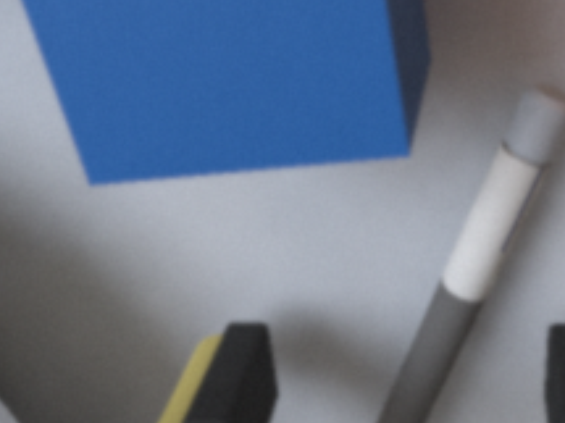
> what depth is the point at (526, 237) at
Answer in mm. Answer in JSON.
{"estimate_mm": 109}
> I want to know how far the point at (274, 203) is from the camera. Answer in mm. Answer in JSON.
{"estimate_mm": 118}
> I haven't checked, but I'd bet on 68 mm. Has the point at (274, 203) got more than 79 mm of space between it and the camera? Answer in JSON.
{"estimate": true}
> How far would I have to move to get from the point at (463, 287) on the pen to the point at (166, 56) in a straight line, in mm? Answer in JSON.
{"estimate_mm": 60}
